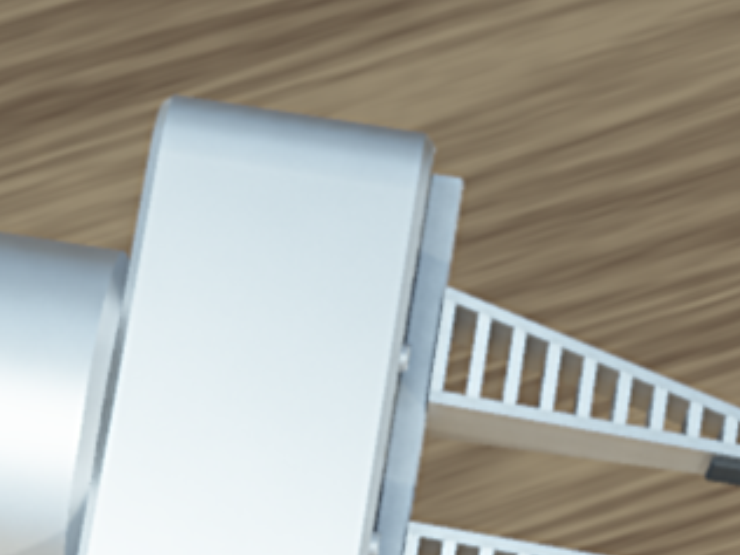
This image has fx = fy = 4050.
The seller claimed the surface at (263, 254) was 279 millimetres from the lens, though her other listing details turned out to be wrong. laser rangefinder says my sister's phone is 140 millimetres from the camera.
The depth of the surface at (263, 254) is 710 millimetres.
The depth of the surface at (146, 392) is 703 millimetres.
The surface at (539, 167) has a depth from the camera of 1125 millimetres.
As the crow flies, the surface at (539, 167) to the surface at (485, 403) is 413 millimetres.
